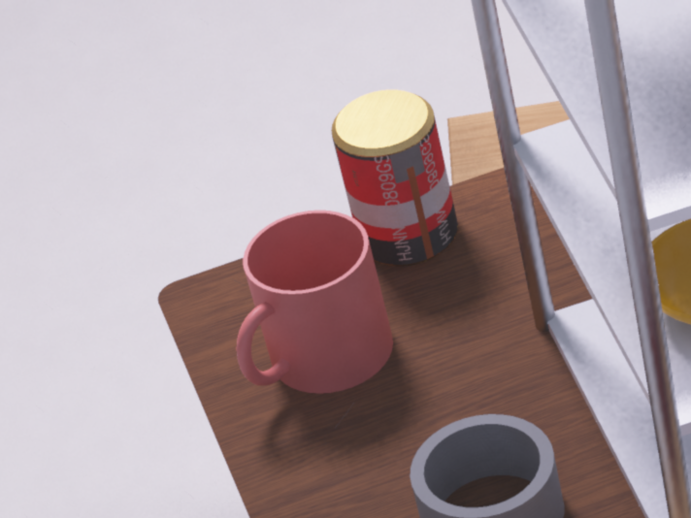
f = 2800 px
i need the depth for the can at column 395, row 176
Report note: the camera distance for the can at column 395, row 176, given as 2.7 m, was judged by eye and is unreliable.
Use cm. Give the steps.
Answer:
Real size ≈ 7.2 cm
Endpoints: (346, 190), (445, 165)
Apparent size = sqrt((445 - 346)^2 + (190 - 165)^2) = 102 px
Distance from the camera = focal length * real size / apparent size = 2800 * 7.2 / 102 = 197.6 cm
